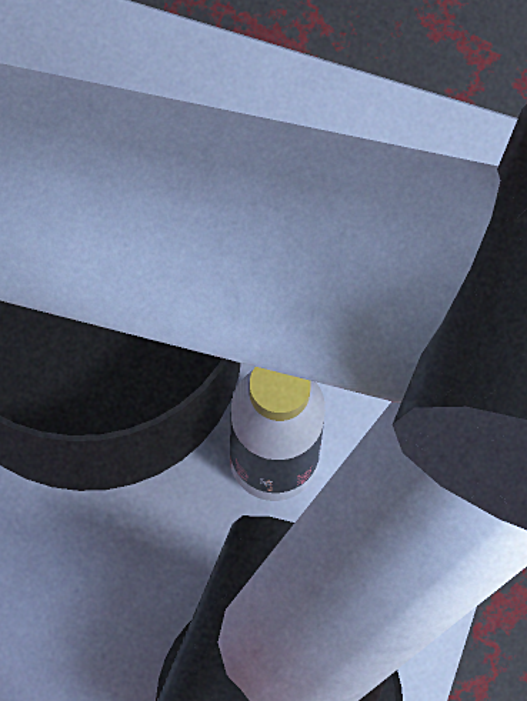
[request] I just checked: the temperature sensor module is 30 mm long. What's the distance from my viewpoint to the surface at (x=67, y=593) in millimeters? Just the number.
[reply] 1458
